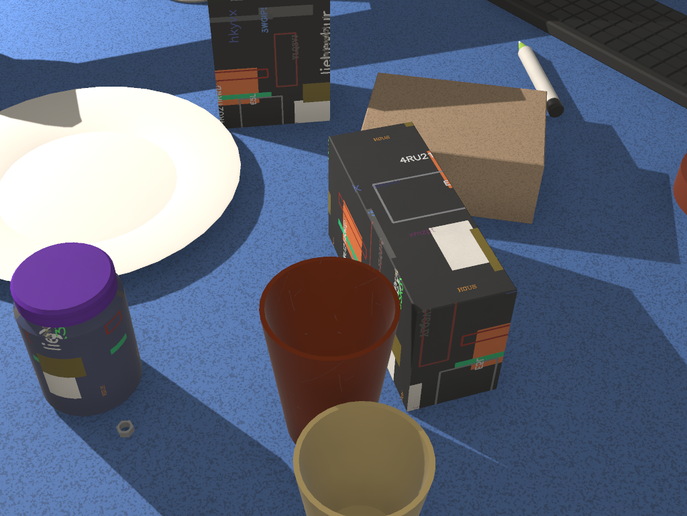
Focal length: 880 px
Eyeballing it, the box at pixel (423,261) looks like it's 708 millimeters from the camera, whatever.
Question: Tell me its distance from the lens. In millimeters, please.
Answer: 546 millimeters.

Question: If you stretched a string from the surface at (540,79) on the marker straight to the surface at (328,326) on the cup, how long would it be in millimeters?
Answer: 411 millimeters.

